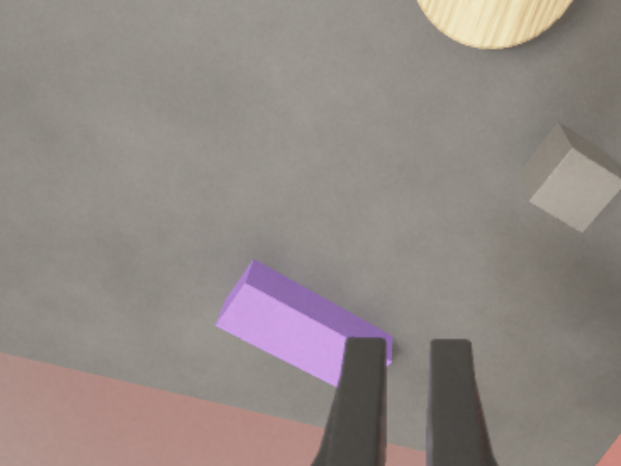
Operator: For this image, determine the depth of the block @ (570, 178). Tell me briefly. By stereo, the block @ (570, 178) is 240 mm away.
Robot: Measured from the camera, the block @ (570, 178) is 240 mm away.
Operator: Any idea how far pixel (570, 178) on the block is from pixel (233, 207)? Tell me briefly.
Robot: The 3D distance between pixel (570, 178) on the block and pixel (233, 207) comes to 145 mm.
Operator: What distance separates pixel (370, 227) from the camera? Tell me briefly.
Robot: In camera coordinates, pixel (370, 227) has a depth of 294 mm.
